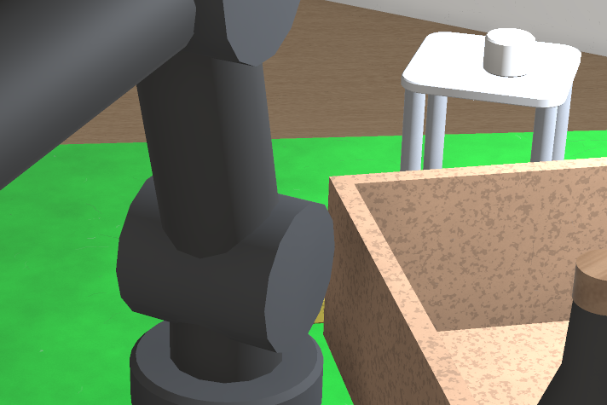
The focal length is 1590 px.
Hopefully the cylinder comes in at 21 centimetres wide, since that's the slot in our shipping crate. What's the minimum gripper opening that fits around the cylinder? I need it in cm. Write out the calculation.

Depth ≈ 116.9 cm
Edge pixels: (484, 50), (533, 54)
Size in pixels = √((533 - 484)² + (54 - 50)²) = 49 px
True size = depth × size in pixels / focal length = 116.9 × 49 / 1590 = 3.6 cm
